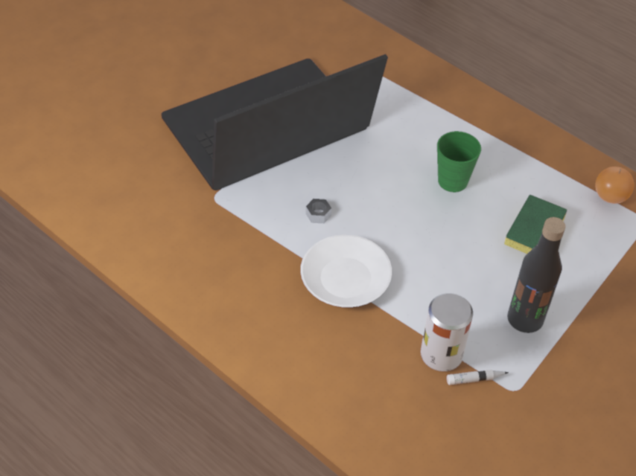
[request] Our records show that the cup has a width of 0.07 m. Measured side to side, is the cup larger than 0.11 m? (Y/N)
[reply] N
